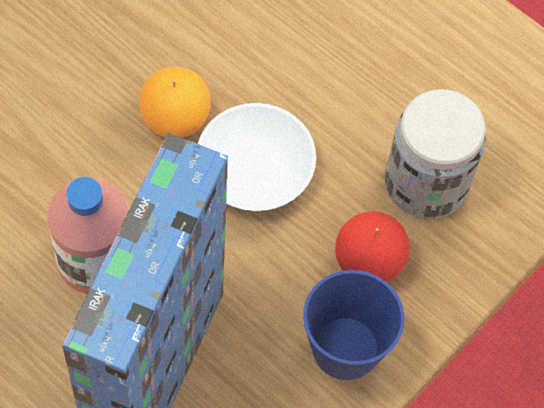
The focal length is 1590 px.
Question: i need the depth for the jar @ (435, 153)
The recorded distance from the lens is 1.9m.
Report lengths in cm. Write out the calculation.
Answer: Depth = 190.0 cm (as stated)
Answer: 190.0 cm
